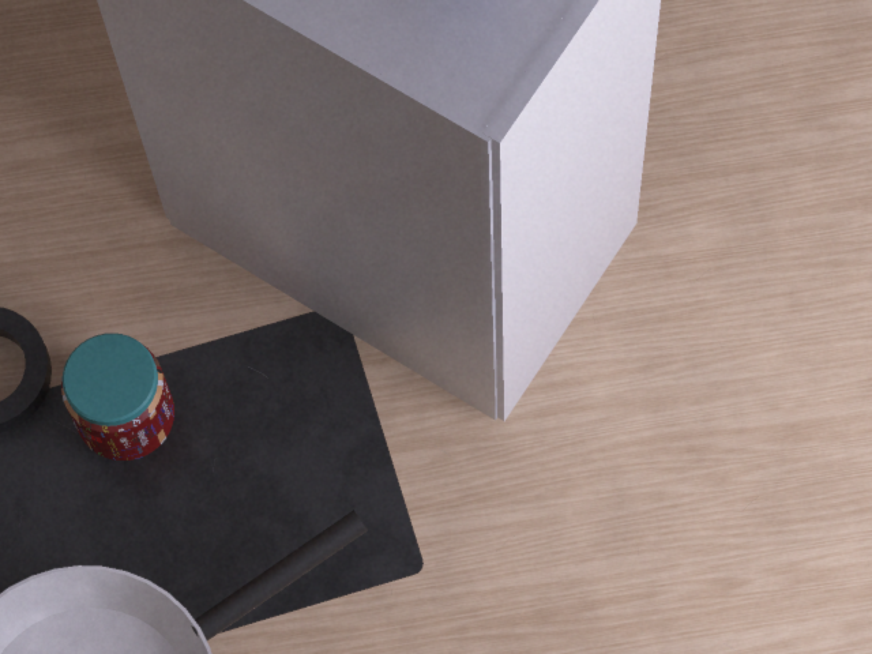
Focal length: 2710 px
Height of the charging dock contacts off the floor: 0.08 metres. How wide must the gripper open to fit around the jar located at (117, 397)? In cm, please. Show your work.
Depth ≈ 233.8 cm
Endpoints: (71, 415), (164, 377)
Size in the image = √((164 − 71)² + (415 − 377)²) = 100 px
Actual size = depth × size in the image / focal length = 233.8 × 100 / 2710 = 8.6 cm
